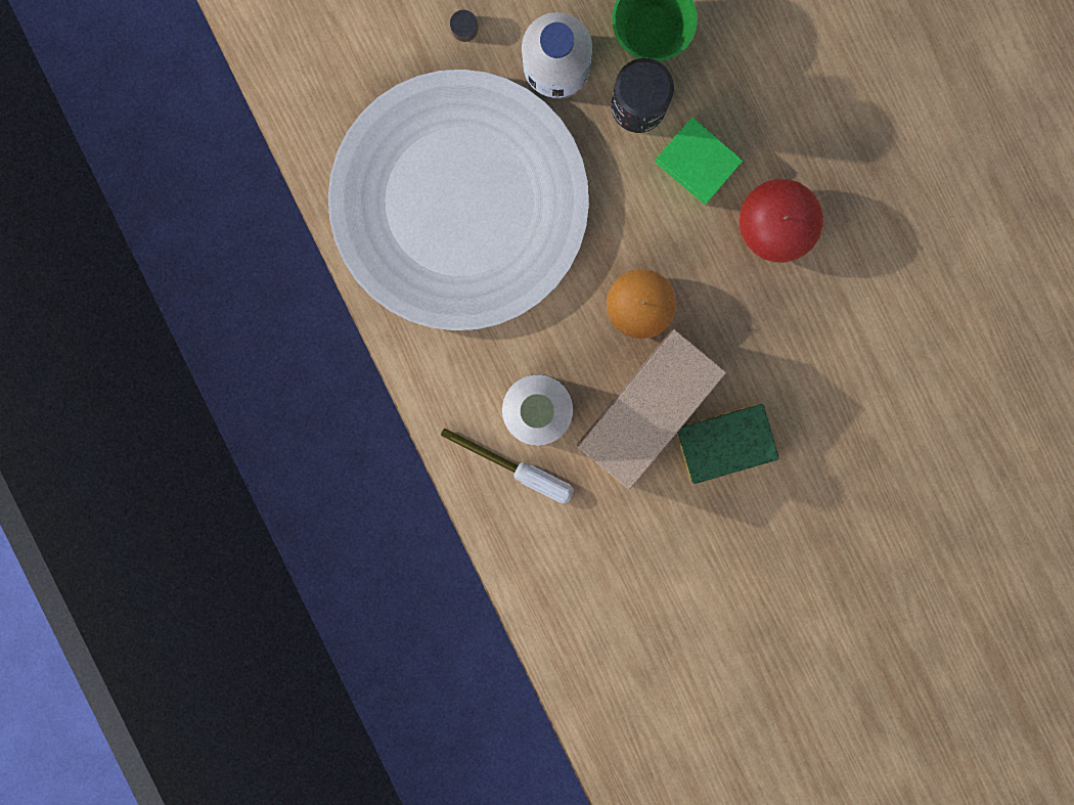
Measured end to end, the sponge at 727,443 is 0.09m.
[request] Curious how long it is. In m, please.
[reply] It's 0.09m long.
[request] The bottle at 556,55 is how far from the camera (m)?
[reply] 1.93m from the camera.
